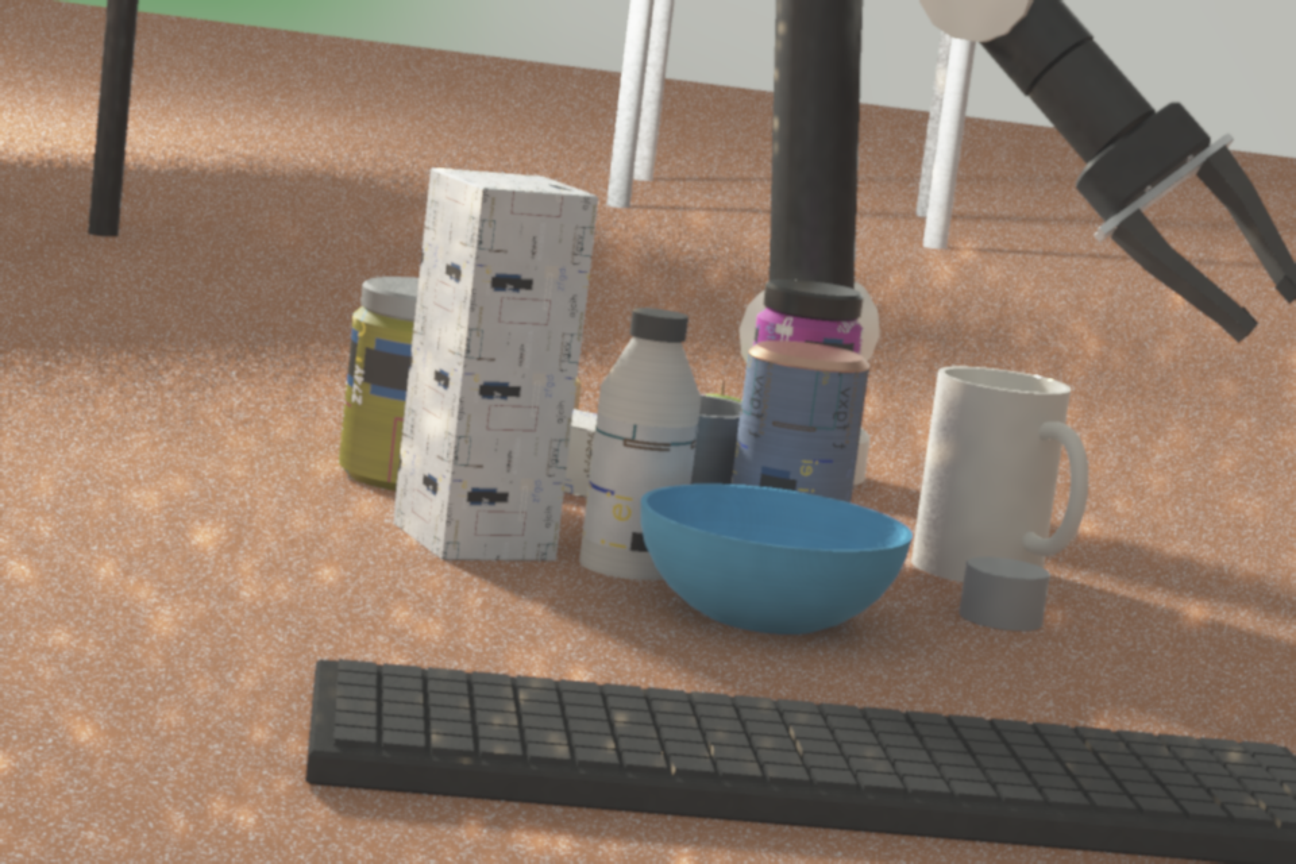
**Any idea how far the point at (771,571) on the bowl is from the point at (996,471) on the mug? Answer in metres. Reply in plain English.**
The distance from the point at (771,571) on the bowl to the point at (996,471) on the mug is 0.24 m.

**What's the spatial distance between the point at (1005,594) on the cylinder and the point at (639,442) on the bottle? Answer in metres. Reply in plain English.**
The straight-line distance between the point at (1005,594) on the cylinder and the point at (639,442) on the bottle is 0.21 m.

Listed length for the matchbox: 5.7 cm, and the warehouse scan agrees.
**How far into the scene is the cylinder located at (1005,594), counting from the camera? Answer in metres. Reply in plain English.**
The range from the camera to the cylinder located at (1005,594) is 1.42 m.

